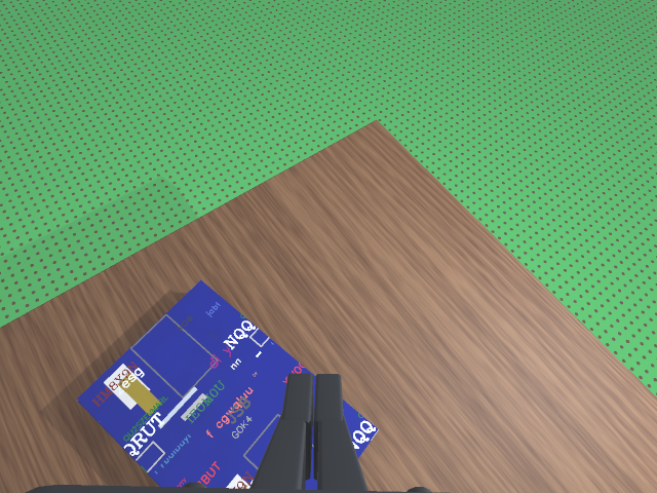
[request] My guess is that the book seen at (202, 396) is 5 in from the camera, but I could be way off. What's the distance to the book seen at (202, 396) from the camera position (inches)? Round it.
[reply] 16 in
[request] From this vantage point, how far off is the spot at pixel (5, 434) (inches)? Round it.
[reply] 16 in
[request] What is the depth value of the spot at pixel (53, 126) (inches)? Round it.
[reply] 54 in
